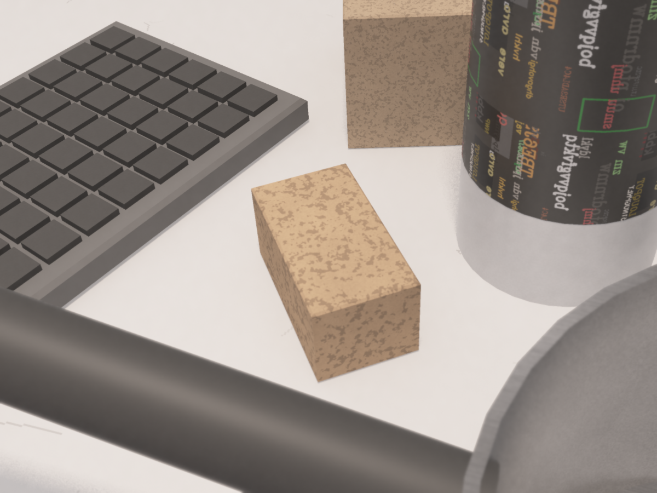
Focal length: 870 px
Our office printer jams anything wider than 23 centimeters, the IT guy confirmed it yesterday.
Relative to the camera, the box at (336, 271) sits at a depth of 28 centimeters.
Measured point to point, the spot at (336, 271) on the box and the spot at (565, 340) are 11 centimeters apart.
